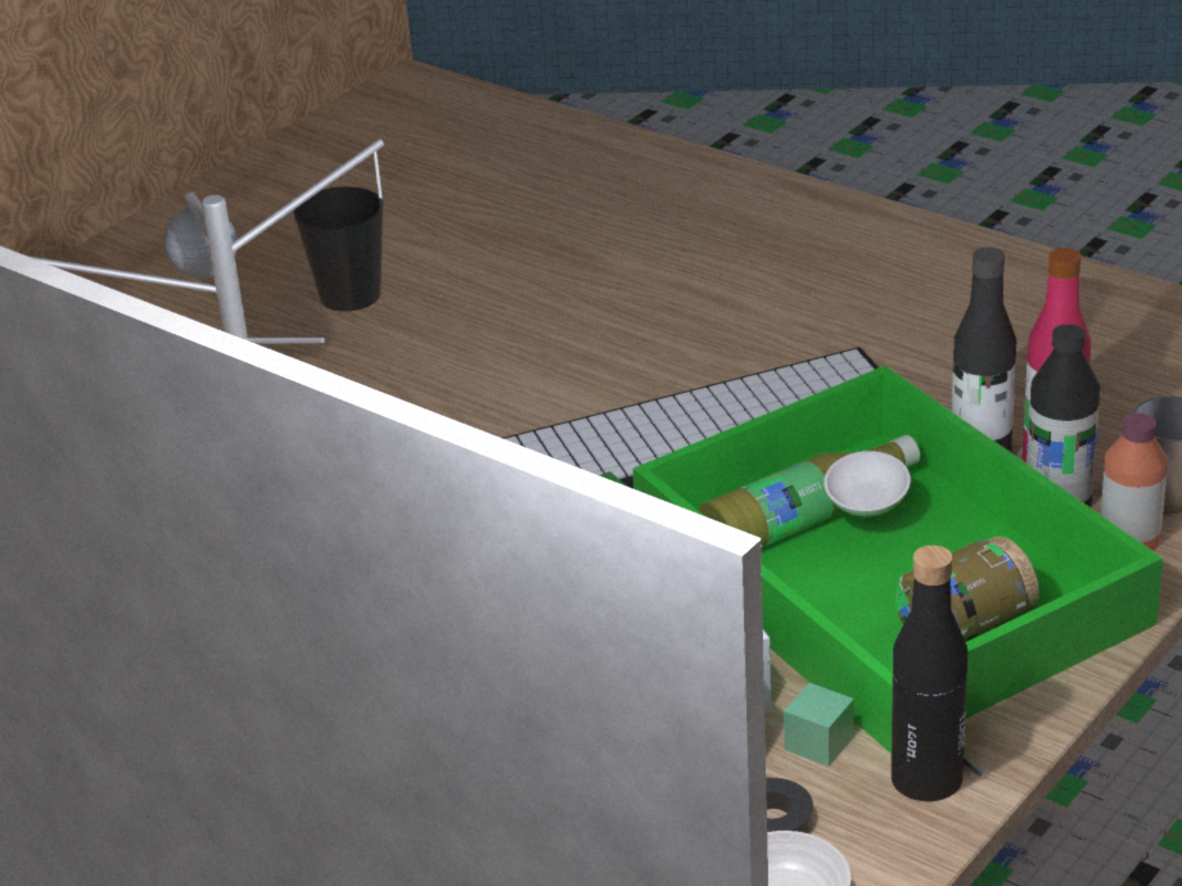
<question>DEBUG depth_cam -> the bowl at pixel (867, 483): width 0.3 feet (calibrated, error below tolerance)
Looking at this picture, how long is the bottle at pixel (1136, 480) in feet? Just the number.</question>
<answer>0.4</answer>
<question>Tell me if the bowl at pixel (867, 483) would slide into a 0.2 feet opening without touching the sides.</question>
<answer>No</answer>
